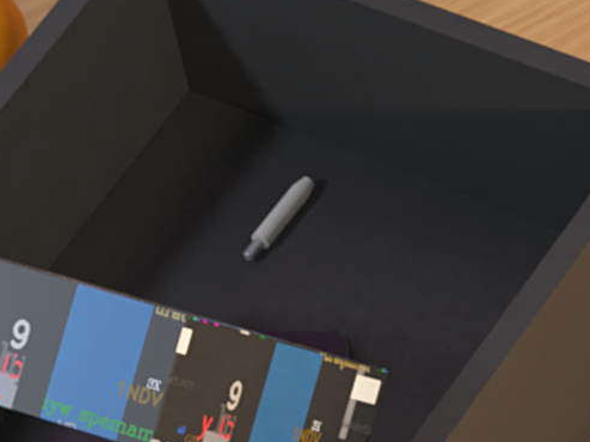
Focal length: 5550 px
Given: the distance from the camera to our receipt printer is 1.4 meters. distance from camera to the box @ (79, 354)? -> Roughly 2.29 meters
